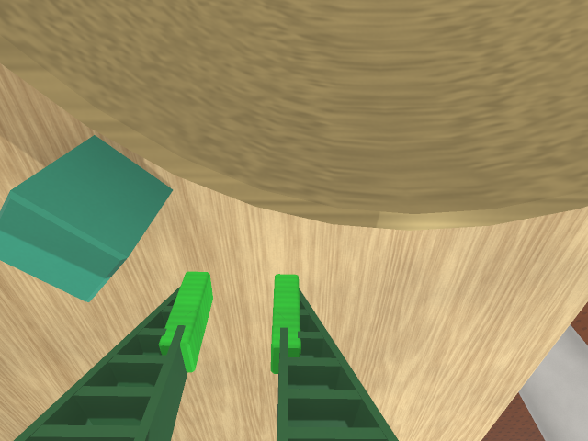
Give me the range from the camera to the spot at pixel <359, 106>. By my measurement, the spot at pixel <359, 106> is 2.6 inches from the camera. Measured from the camera, the spot at pixel <359, 106> is 2.6 inches away.
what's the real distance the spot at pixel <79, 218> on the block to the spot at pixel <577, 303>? The segment joining the spot at pixel <79, 218> on the block and the spot at pixel <577, 303> has a length of 7.5 inches.
